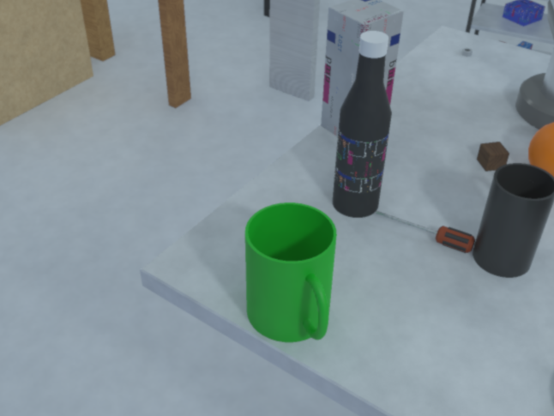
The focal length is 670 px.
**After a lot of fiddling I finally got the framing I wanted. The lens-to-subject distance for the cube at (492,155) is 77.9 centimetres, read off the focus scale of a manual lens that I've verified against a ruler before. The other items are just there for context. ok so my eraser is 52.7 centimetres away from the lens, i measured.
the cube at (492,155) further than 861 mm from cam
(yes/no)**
No.

